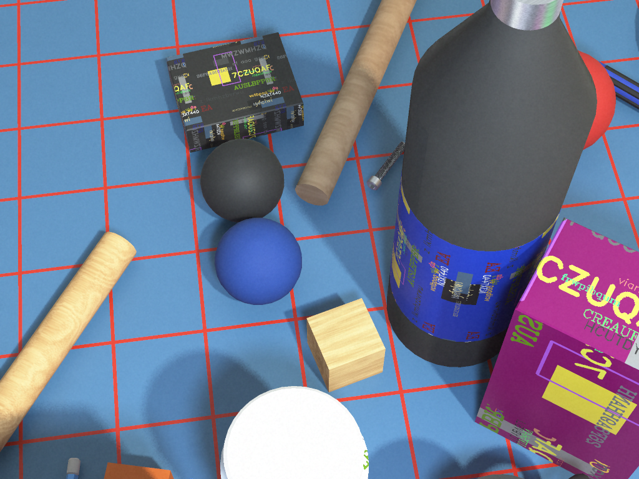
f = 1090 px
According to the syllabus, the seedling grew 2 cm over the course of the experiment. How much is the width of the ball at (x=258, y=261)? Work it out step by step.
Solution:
Distance: about 69.1 cm
Edges: (214, 261), (301, 261)
Size in pixels = 301 - 214 = 87 px
Physical size = distance * size in pixels / focal length = 69.1 * 87 / 1090 = 5.5 cm
